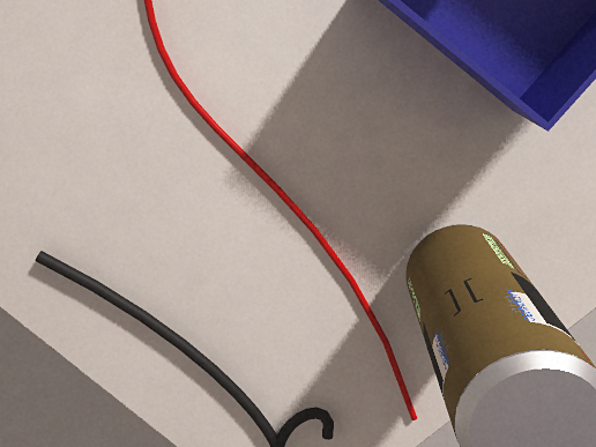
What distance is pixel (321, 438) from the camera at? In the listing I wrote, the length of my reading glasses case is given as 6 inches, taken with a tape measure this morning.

15 inches

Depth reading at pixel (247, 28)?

12.2 inches

